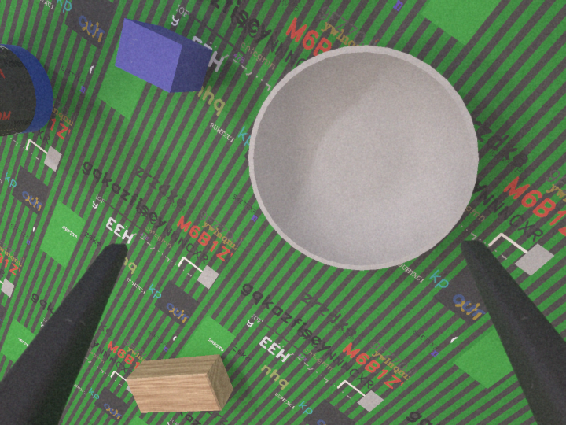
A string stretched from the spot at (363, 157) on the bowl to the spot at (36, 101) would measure 23.4 centimetres.
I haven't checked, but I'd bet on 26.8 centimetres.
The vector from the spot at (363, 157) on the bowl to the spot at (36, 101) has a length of 23.4 centimetres.
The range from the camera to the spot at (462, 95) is 21.2 centimetres.
